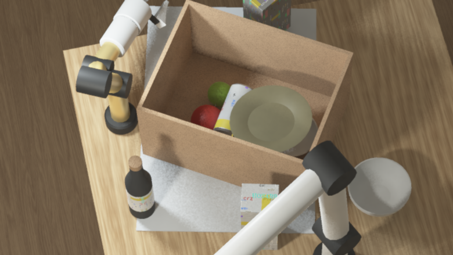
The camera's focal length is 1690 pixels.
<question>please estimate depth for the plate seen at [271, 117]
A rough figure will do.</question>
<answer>3.8 meters</answer>
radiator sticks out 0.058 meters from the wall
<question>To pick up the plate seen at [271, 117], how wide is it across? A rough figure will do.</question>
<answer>0.2 meters</answer>
